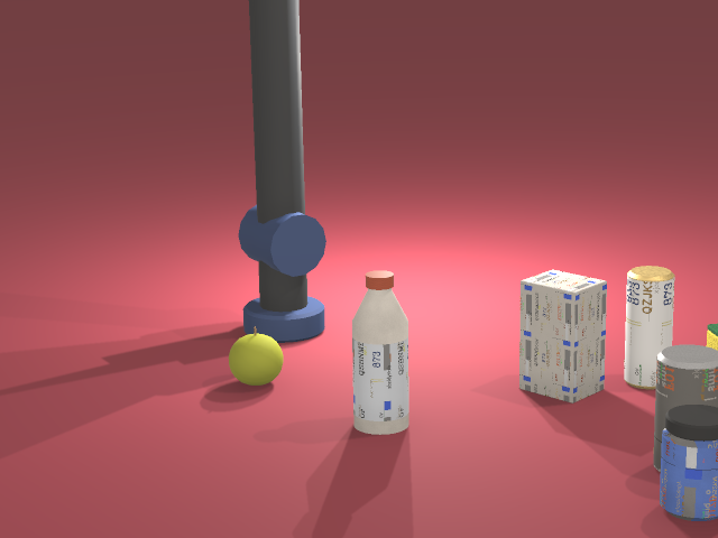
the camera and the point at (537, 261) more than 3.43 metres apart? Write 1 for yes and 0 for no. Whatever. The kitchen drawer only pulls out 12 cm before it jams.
0
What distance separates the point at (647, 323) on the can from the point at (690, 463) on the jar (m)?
0.36
